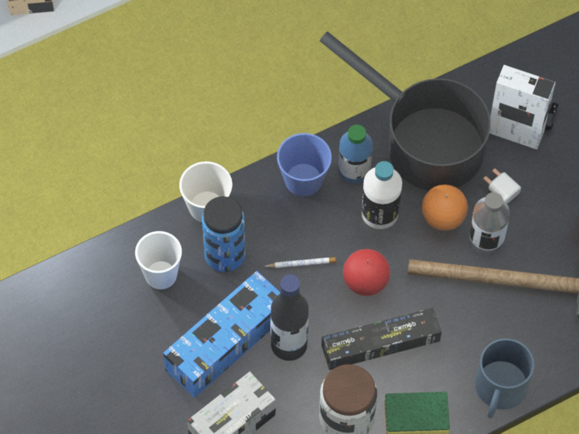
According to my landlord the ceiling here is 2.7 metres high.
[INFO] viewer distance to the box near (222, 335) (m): 3.3
